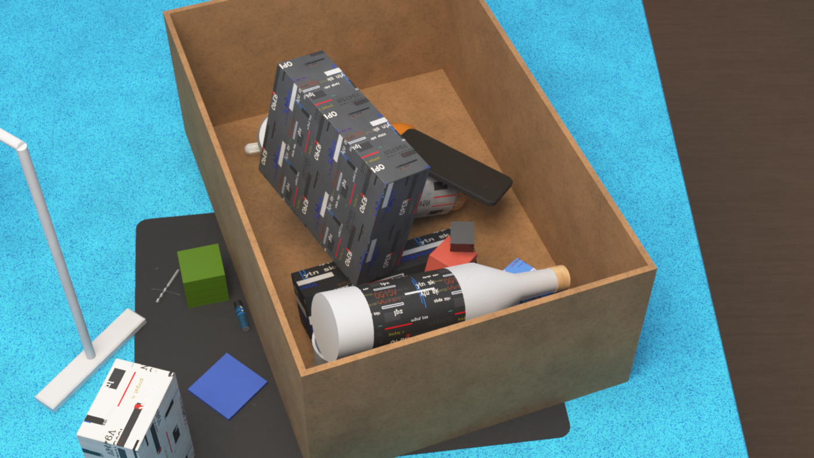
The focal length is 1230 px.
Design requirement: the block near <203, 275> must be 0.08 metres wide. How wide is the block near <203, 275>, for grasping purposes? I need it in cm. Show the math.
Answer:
Depth ≈ 152.4 cm
Edges: (183, 279), (224, 271)
Apparent size = √((224 - 183)² + (279 - 271)²) = 42 px
True size = depth · apparent size / focal length = 152.4 · 42 / 1230 = 5.2 cm
